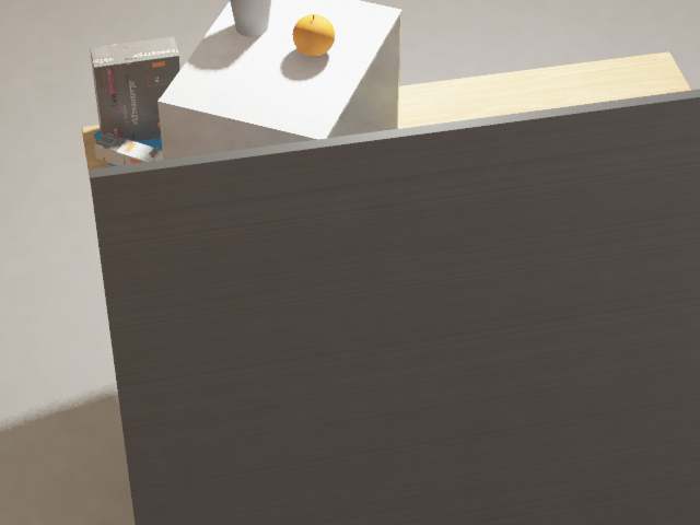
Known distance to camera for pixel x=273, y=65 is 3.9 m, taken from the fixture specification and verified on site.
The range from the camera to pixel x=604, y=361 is 3.9 m.
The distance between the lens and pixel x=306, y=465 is 4 m.
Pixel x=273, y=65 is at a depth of 3.9 m.
